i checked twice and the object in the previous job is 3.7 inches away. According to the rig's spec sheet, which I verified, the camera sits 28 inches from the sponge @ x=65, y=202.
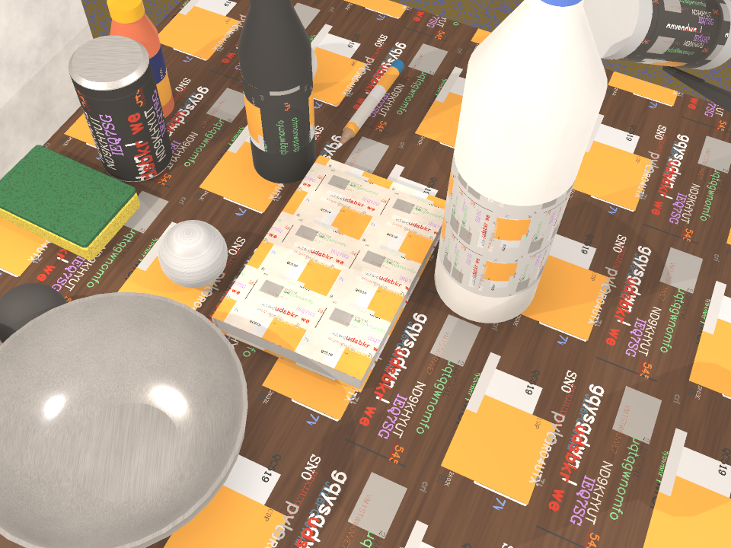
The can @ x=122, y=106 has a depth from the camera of 26.7 inches.
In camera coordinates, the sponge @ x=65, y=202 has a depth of 28 inches.
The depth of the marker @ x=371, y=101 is 31.8 inches.
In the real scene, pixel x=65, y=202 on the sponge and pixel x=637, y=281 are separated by 19.8 inches, point to point.
